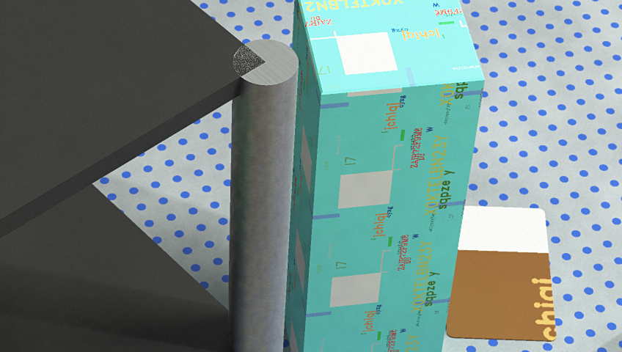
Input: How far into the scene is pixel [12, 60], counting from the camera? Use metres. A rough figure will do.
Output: 0.61
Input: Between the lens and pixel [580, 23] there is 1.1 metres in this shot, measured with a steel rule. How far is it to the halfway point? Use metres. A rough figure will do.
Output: 0.55
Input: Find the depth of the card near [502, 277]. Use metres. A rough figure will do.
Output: 0.97
